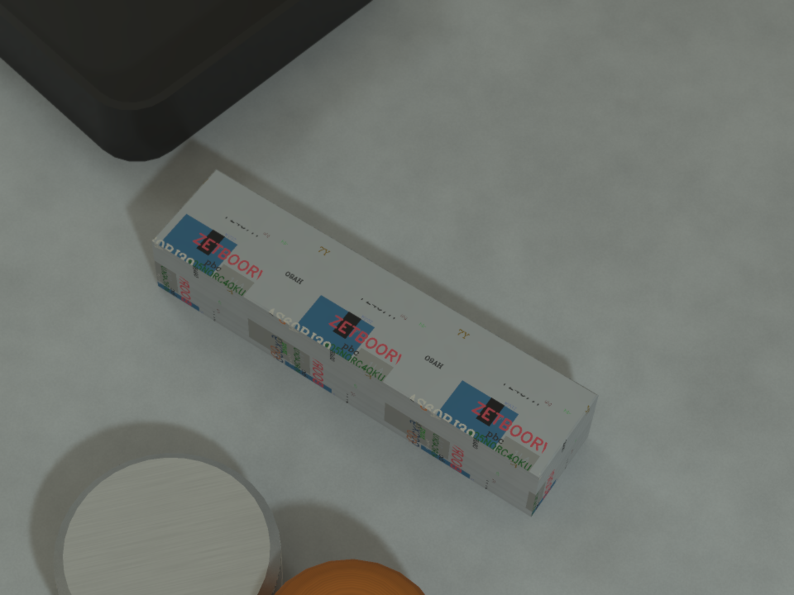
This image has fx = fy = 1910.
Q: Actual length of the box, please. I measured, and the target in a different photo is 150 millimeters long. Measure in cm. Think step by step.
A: Distance ≈ 77.6 cm
Edges: (174, 214), (571, 460)
Apparent size = √((571 − 174)² + (460 − 214)²) = 467 px
True size = distance × apparent size / focal length = 77.6 × 467 / 1910 = 19.0 cm
